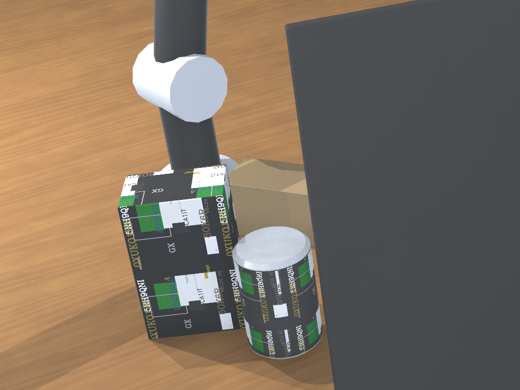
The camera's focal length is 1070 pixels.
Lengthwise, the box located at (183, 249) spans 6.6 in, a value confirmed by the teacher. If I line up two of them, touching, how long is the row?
13.2 in
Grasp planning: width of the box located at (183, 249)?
about 4 in
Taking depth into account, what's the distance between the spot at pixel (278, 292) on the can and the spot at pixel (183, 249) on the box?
about 4.3 in
